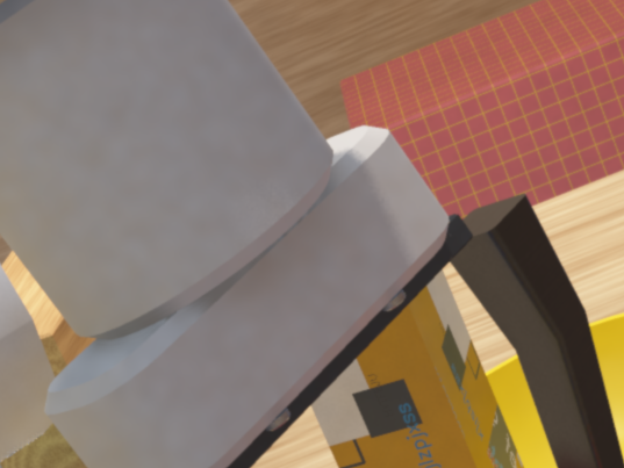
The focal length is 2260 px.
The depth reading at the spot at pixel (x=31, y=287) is 106 cm.
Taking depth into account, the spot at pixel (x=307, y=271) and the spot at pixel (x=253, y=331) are 1.6 cm apart.
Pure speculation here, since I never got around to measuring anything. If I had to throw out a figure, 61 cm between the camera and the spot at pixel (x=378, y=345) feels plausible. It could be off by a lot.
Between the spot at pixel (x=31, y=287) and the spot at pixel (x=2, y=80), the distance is 70.7 cm.
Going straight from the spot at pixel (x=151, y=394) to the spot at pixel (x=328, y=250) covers 4.4 cm.
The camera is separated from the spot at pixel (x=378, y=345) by 64.2 cm.
